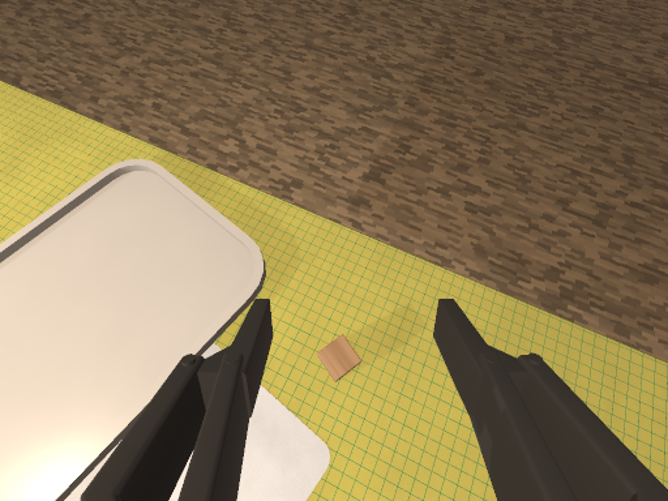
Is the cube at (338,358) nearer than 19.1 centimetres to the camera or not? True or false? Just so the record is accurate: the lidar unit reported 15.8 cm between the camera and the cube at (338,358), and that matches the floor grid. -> true
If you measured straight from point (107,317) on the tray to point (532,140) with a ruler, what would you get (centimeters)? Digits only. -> 118.4
